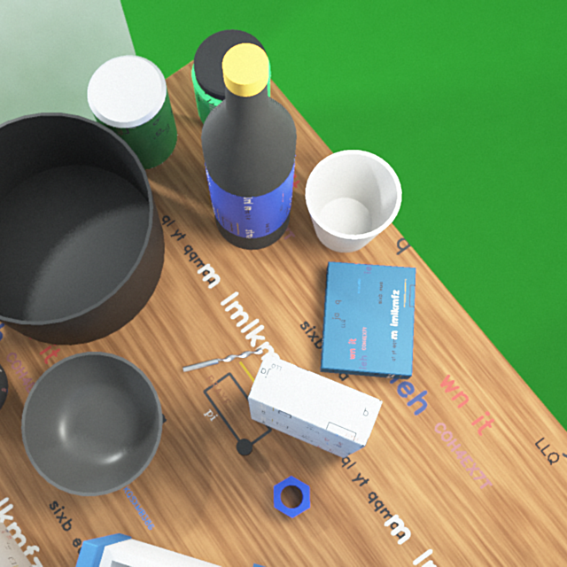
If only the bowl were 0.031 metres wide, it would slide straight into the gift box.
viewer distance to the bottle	0.63 metres
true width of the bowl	0.129 metres
